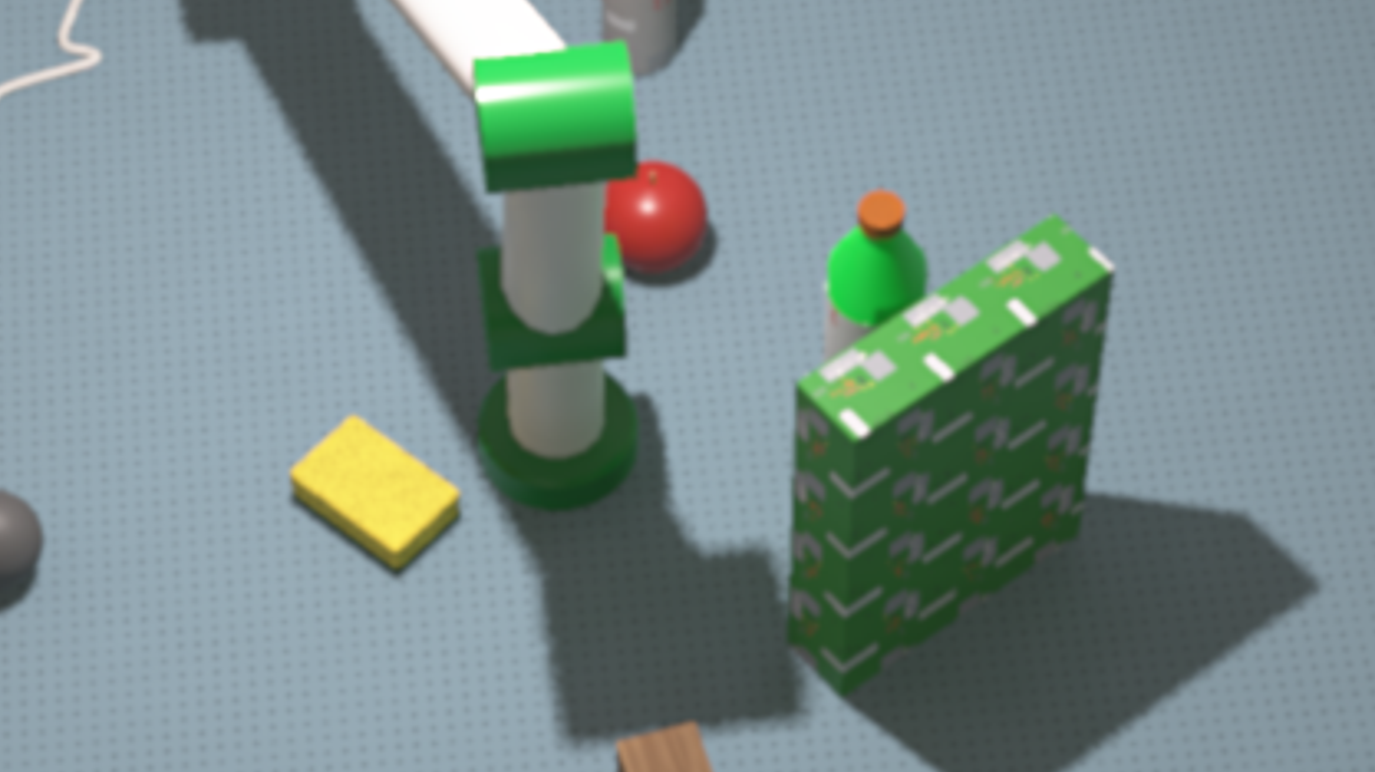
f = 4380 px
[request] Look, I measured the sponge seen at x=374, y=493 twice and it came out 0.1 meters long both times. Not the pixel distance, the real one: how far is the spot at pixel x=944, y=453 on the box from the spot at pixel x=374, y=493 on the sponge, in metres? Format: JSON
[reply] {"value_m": 0.4}
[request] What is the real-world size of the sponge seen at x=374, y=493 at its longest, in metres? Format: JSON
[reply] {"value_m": 0.1}
